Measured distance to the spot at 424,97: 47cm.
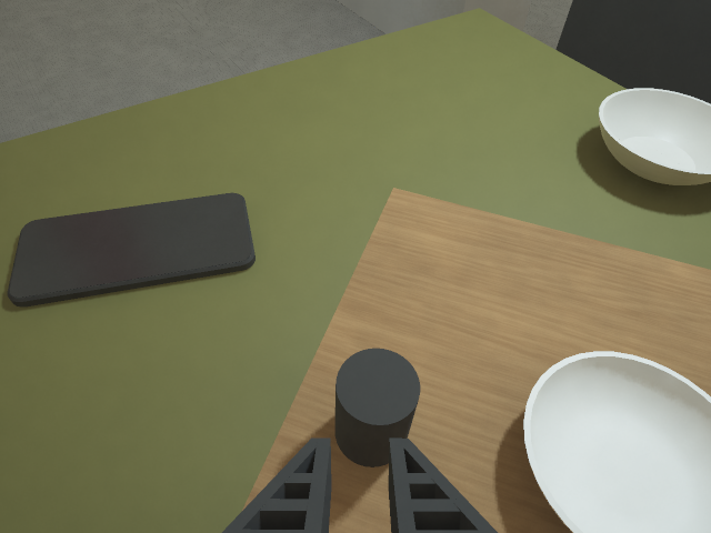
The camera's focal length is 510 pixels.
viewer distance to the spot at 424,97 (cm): 47
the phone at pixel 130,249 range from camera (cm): 32
